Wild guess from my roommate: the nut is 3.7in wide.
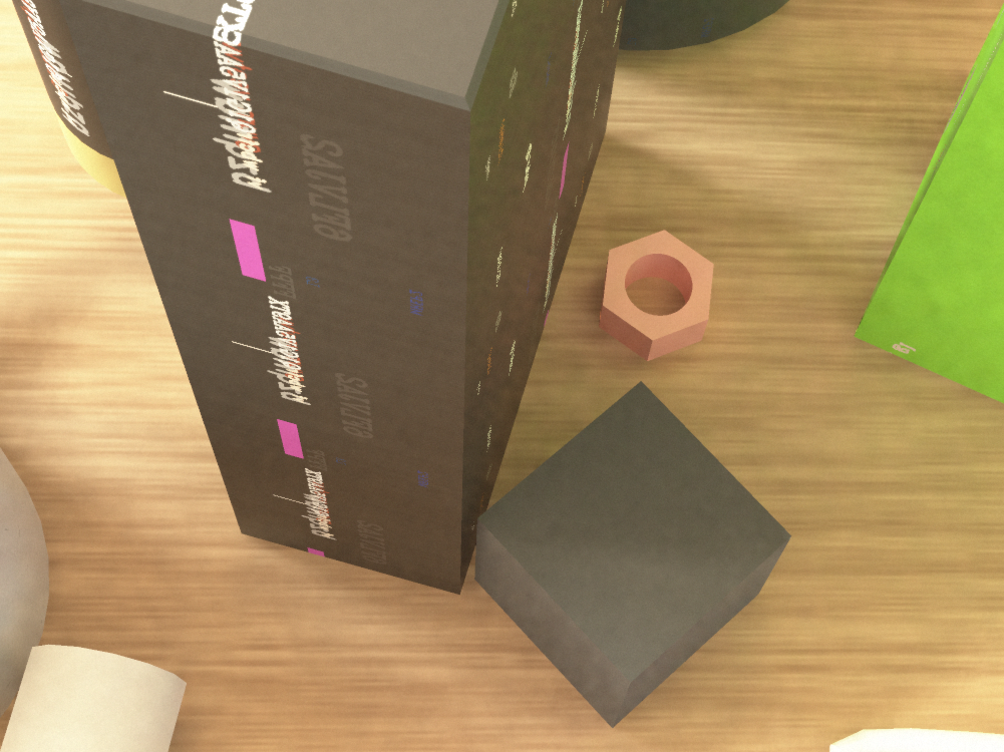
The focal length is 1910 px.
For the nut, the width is 0.8in.
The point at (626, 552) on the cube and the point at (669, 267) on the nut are 2.8in apart.
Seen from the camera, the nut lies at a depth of 13.9in.
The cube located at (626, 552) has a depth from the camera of 11.8in.
